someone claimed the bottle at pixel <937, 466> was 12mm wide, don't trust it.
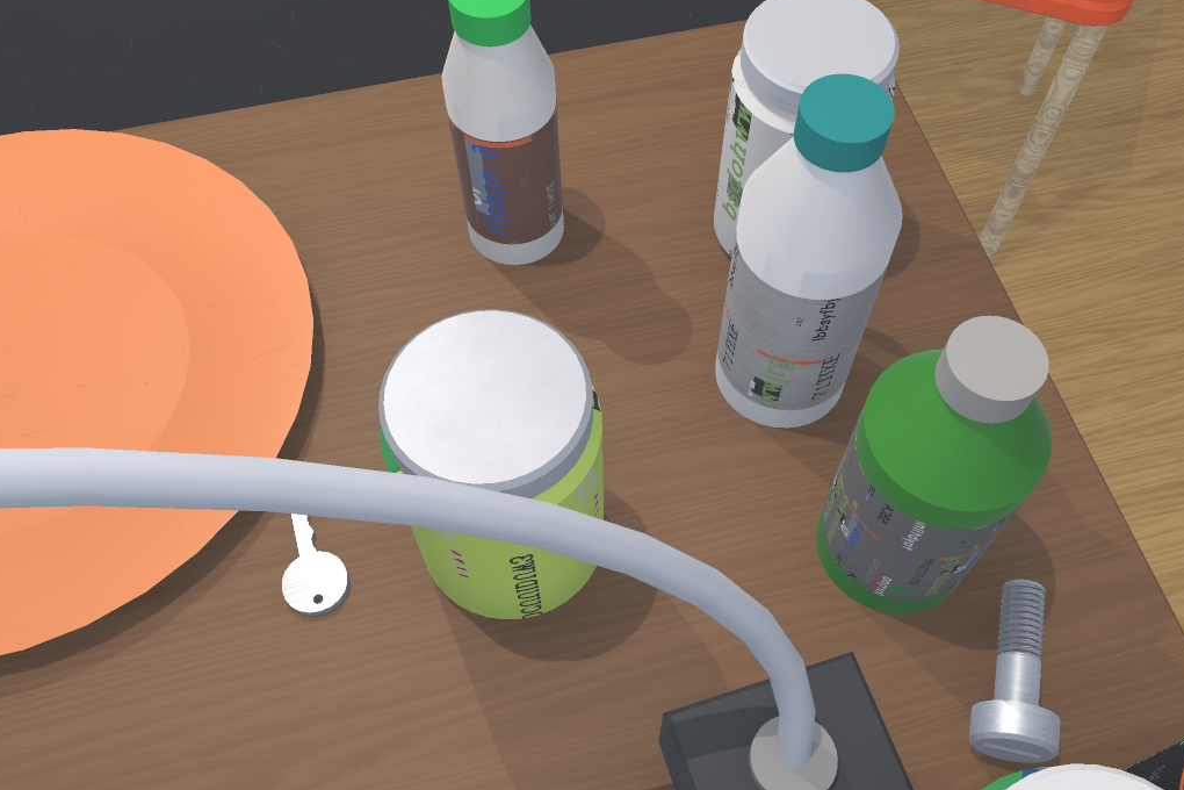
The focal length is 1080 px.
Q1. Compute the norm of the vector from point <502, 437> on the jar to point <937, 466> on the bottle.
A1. 136mm

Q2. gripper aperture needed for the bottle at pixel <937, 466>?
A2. 59mm

